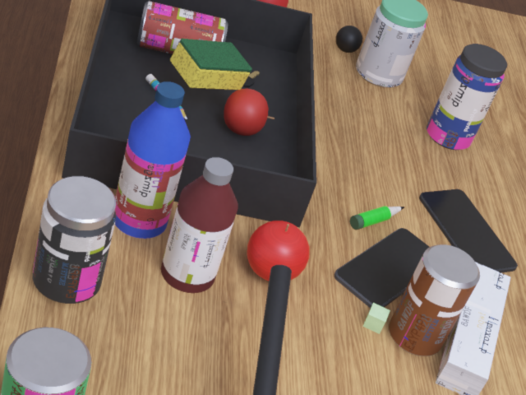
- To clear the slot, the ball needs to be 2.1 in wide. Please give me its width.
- My estimate is 1.6 in.
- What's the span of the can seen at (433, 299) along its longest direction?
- Maybe 5.2 in.
